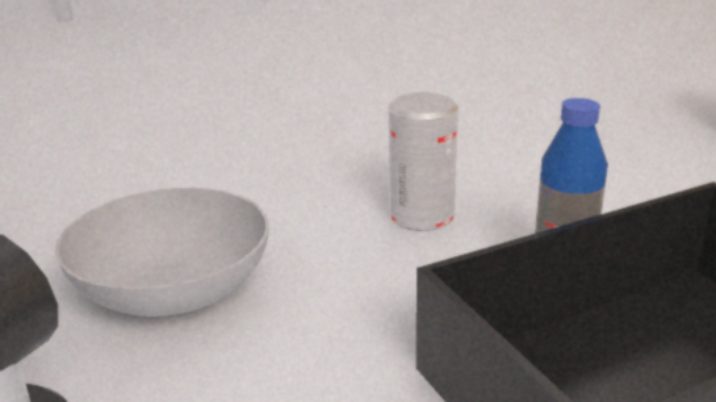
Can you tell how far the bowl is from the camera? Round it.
73 centimeters
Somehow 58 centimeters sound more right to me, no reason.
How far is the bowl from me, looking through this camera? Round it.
73 centimeters
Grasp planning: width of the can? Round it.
6 centimeters
